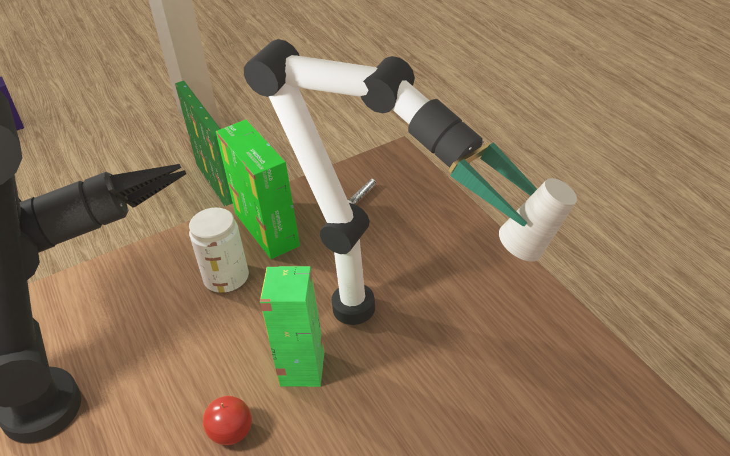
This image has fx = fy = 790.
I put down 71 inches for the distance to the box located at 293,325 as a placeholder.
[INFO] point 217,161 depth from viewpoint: 106 inches.
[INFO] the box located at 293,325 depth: 47 inches.
